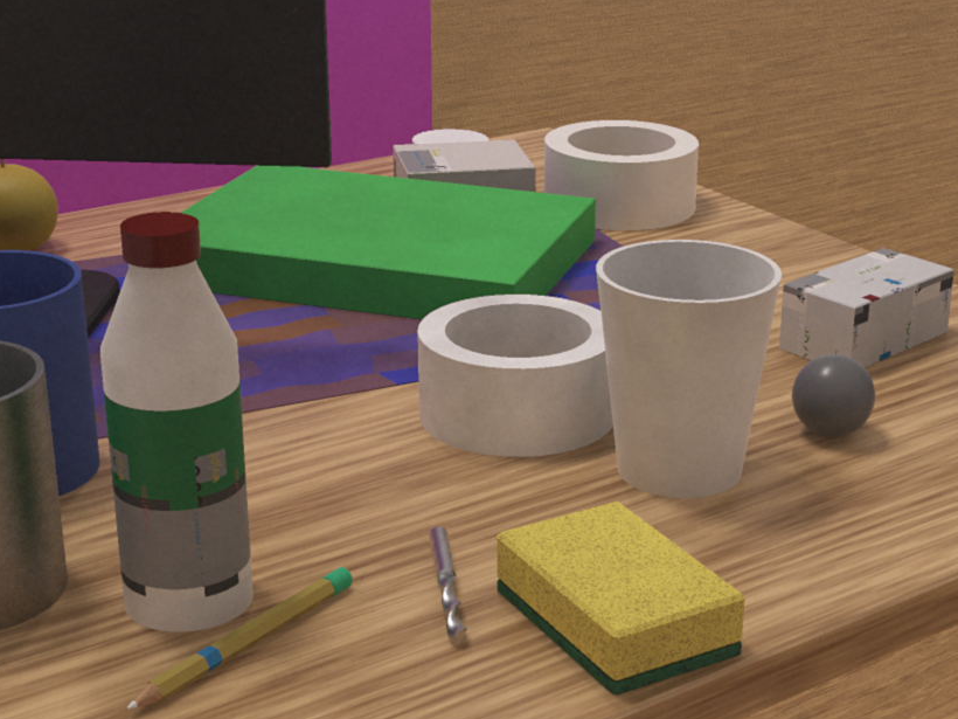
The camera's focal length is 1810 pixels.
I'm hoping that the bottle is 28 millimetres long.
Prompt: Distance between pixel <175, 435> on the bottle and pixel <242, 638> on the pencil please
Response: Straight line: 87 millimetres.

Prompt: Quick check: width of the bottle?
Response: Close to 52 millimetres.

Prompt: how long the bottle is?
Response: It's about 173 millimetres long.

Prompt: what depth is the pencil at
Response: It's 729 millimetres away.

